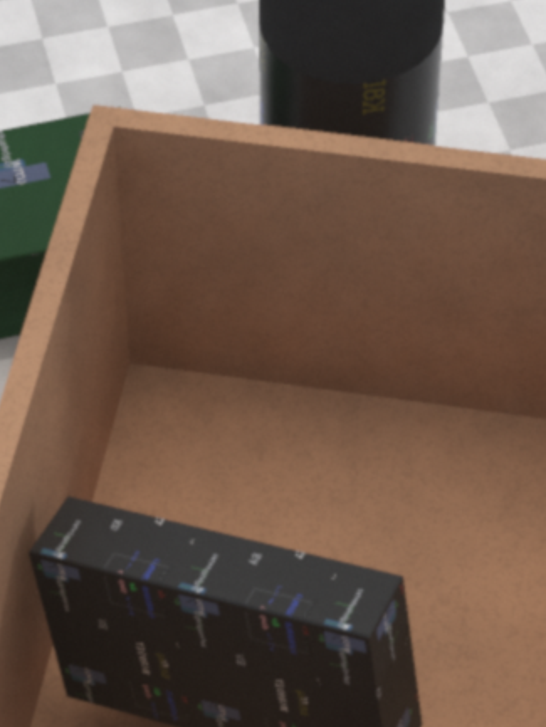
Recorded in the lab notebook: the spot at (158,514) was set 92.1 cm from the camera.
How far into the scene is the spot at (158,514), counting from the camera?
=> Using the given value, 92.1 cm.
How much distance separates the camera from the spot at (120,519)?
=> That's 80 cm.
